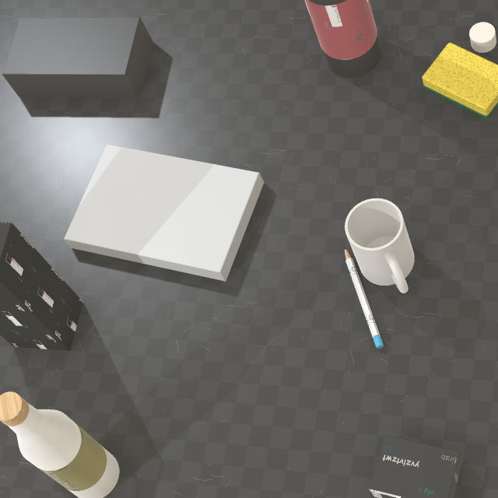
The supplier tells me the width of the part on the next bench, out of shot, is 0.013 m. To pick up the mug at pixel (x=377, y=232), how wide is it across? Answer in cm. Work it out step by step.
Depth ~ 139.0 cm
Edges: (355, 255), (409, 238)
Size in pixels = sqrt((409 - 355)**2 + (255 - 238)**2) = 57 px
Focal length ~ 1220 px
Physical size = depth * size in pixels / focal length = 139.0 * 57 / 1220 = 6.5 cm
